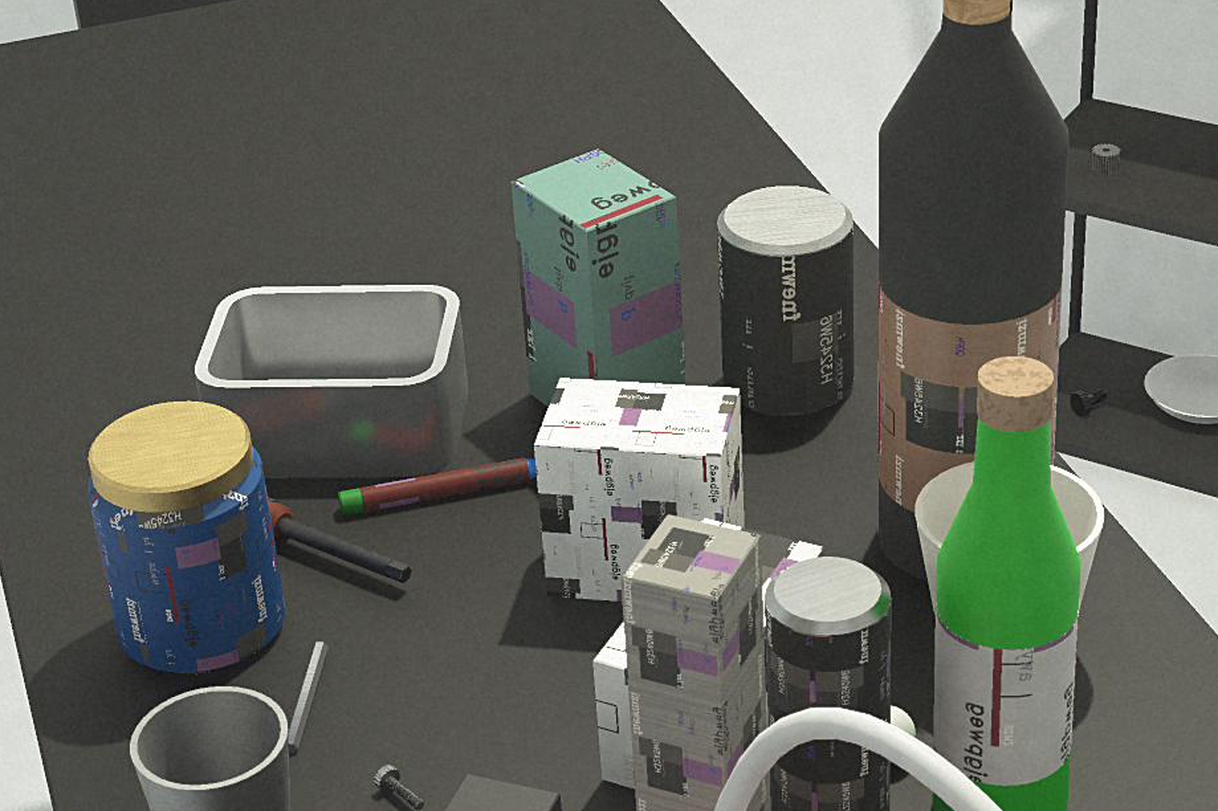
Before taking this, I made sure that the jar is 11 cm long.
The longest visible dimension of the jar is 11 cm.
